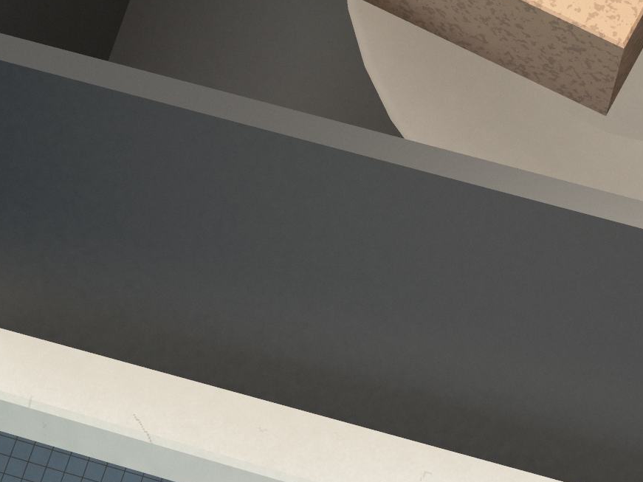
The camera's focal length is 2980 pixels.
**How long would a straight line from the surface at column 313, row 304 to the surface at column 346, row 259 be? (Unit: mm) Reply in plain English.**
roughly 34 millimetres

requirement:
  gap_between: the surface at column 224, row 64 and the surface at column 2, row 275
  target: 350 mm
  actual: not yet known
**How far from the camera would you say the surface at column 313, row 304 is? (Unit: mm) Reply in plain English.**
That's 816 millimetres.

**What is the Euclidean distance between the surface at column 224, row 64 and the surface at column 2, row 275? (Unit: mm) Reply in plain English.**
Roughly 116 millimetres in a straight line.

